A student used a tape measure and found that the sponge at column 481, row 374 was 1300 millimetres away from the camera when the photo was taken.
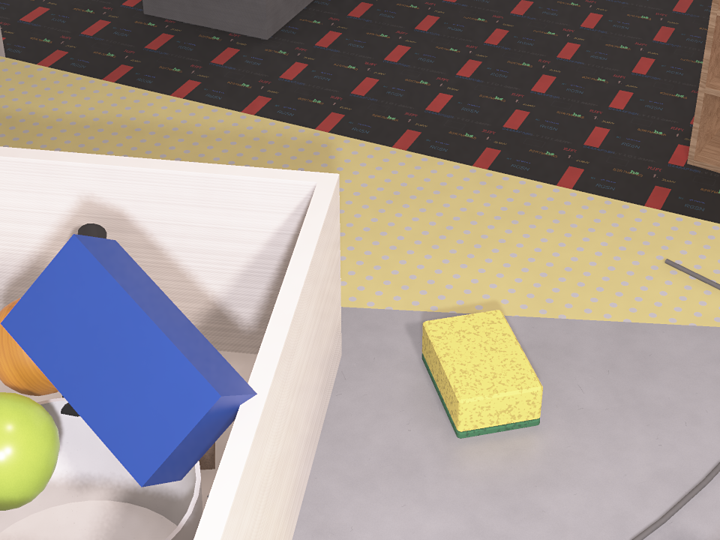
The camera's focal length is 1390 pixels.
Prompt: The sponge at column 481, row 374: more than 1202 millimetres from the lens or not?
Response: Yep

